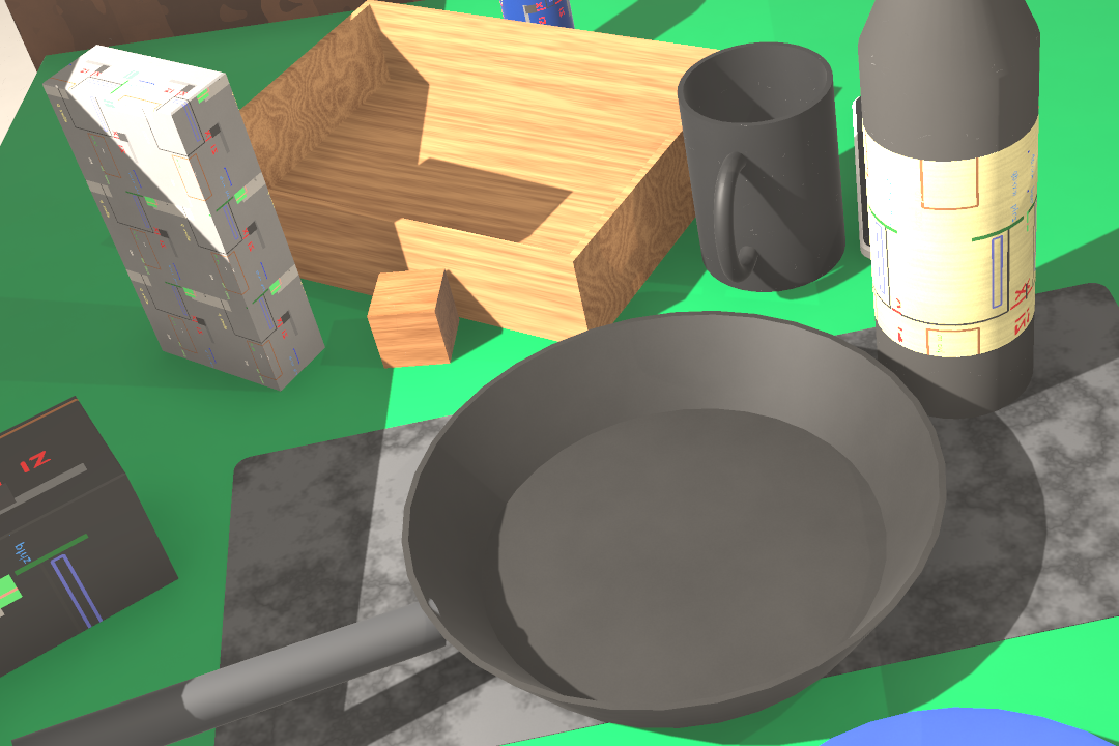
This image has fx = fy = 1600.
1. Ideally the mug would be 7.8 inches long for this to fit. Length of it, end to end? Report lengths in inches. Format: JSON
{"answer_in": 5.2}
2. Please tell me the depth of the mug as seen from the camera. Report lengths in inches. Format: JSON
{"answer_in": 32}
